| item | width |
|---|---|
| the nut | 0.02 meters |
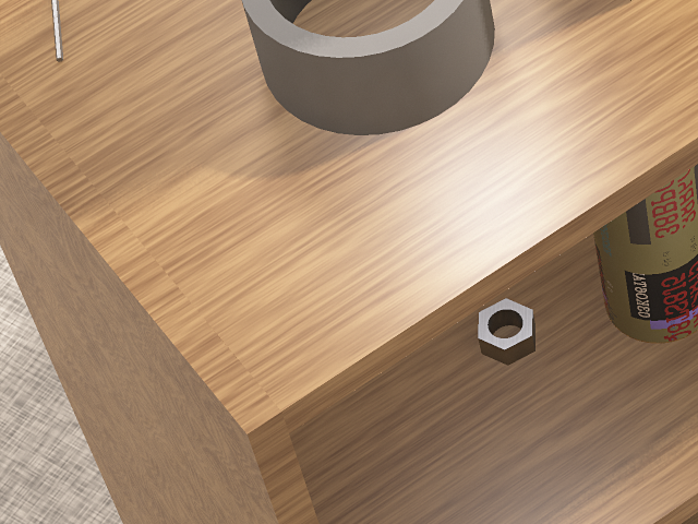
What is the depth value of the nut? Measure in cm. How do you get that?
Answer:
Actual size ≈ 2.0 cm, as given
Edges: (479, 331), (534, 331)
Size in pixels = 534 - 479 = 55 px
Focal length ≈ 2830 px
Depth = focal length · actual size / size in pixels = 2830 · 2.0 / 55 = 102.9 cm
